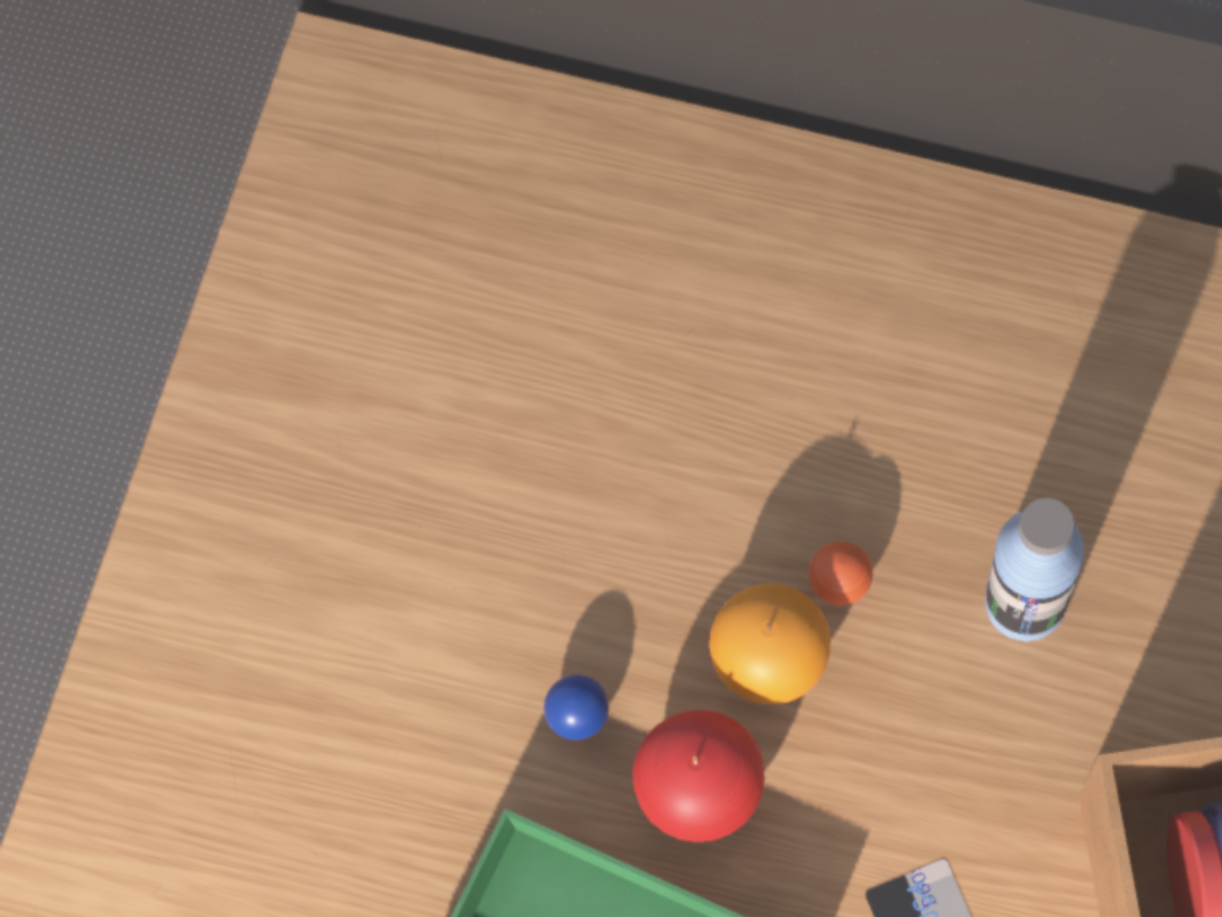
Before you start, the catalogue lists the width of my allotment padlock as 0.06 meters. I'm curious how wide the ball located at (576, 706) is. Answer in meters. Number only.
0.04
